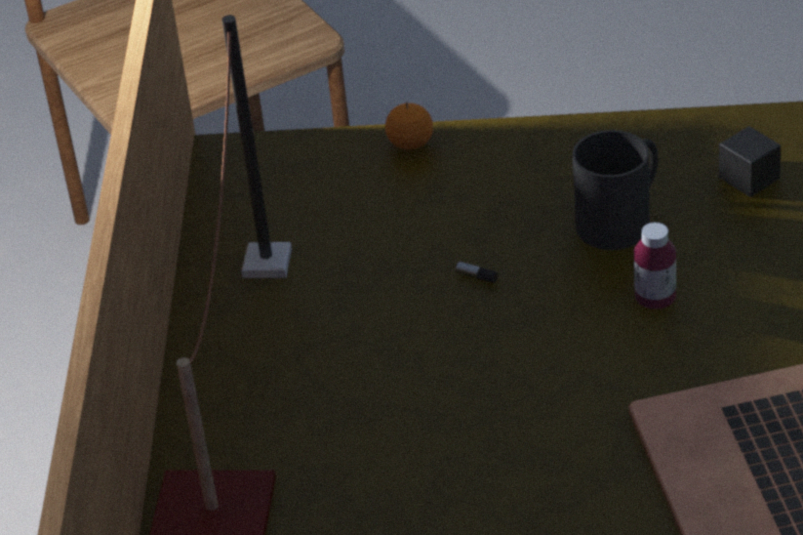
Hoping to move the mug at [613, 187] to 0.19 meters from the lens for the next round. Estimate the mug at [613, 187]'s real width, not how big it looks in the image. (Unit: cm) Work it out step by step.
Distance from the camera ≈ 263.5 cm
Endpoints: (574, 189), (648, 189)
Apparent span = 648 - 574 = 74 px
Focal length ≈ 2190 px
Physical span = distance from the camera · apparent span / focal length = 263.5 · 74 / 2190 = 8.9 cm
